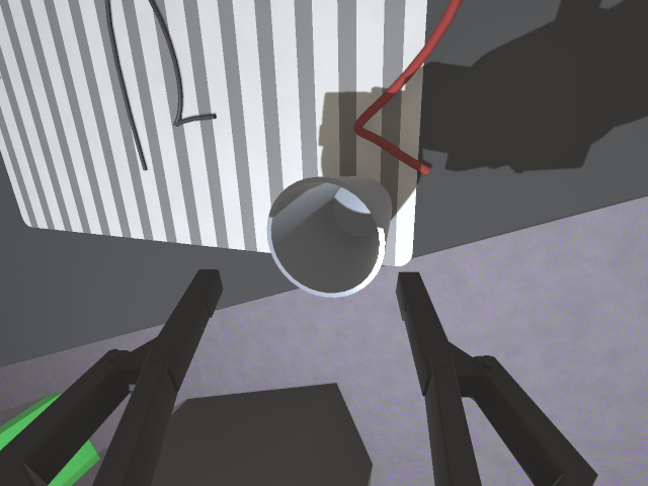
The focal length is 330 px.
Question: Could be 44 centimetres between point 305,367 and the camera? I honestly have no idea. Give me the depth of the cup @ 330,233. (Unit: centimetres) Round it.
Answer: Approximately 27 centimetres

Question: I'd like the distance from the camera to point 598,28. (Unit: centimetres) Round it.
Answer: Approximately 19 centimetres

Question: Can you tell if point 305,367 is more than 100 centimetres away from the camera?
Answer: Yes

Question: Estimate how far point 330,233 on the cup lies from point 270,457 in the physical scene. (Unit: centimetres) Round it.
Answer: Approximately 103 centimetres

